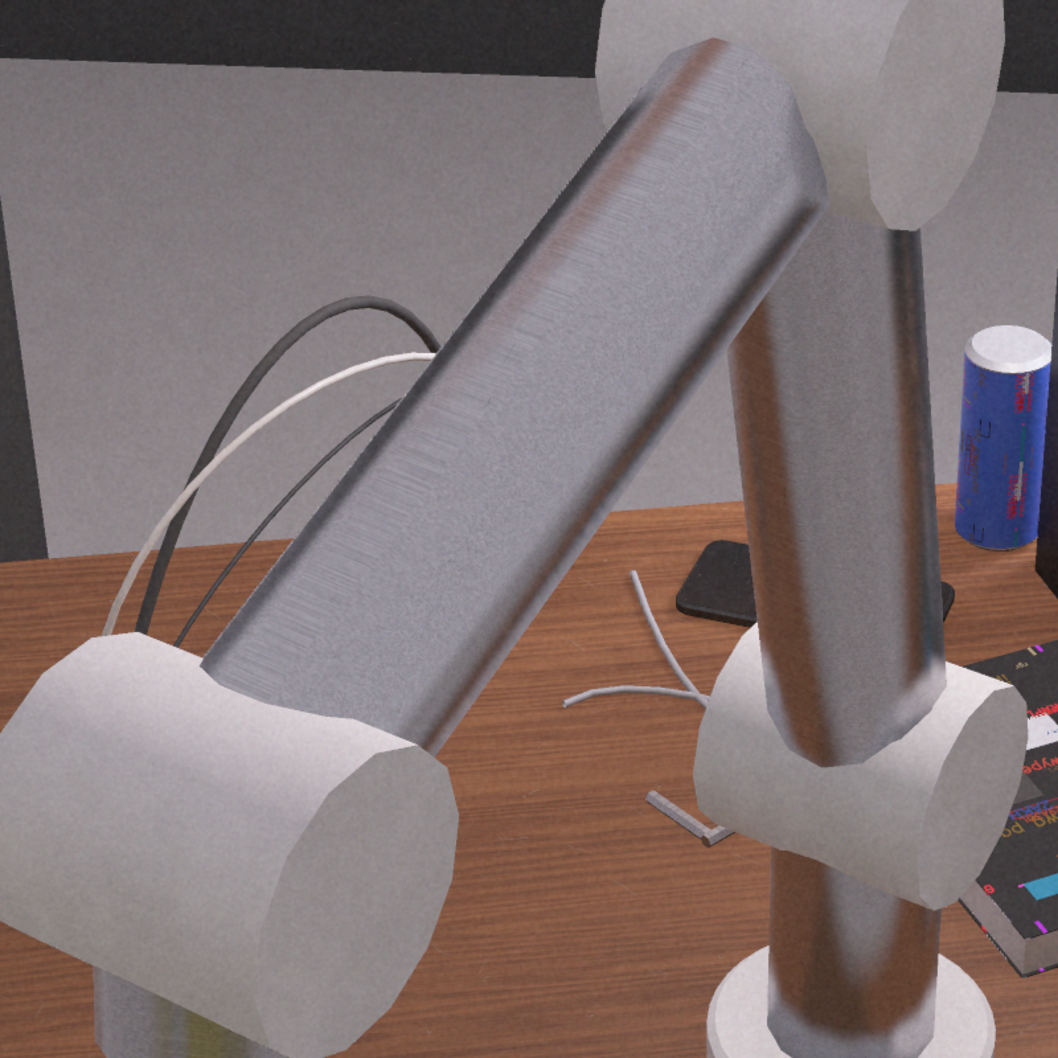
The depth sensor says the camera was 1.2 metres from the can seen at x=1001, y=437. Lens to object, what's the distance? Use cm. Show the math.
Distance from the camera = 120.0 cm, as given
No estimate is needed, so the answer is 120.0 cm.
